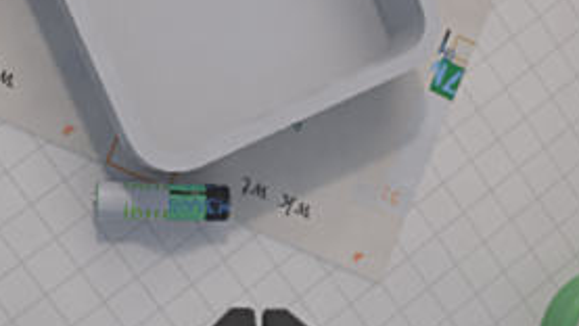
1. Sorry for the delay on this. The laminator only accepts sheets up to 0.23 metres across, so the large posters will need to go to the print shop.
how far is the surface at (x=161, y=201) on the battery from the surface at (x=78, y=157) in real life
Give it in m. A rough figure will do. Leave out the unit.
0.05
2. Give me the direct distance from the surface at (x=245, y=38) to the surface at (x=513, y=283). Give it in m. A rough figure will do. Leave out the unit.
0.2
